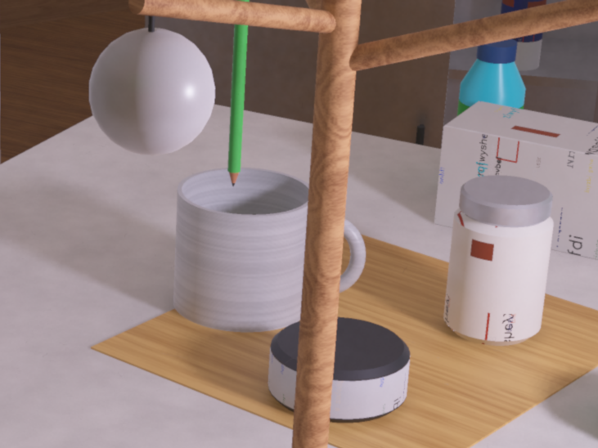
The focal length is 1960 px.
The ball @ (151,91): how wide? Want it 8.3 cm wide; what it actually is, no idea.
About 5 cm.
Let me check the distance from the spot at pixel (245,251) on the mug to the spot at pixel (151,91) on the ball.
About 50.3 cm.
